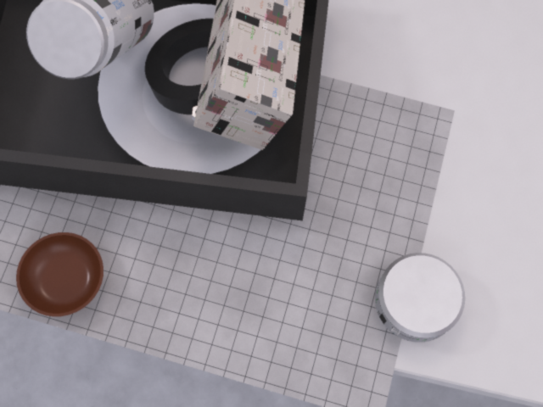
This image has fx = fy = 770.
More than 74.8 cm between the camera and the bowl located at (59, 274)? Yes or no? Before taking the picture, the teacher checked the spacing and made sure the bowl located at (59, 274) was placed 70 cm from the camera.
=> No
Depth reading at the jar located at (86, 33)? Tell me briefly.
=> Depth: 61.6 cm.
